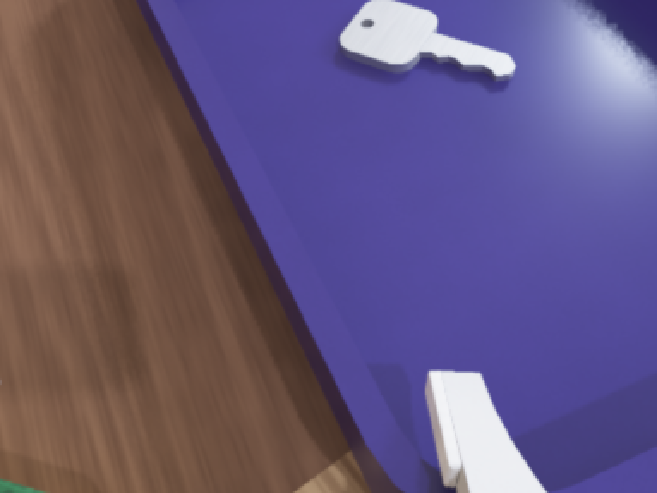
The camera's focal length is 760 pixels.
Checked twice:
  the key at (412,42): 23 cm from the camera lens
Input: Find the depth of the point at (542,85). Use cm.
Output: About 22.1 cm.
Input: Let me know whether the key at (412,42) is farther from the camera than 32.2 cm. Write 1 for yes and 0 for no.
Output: 0
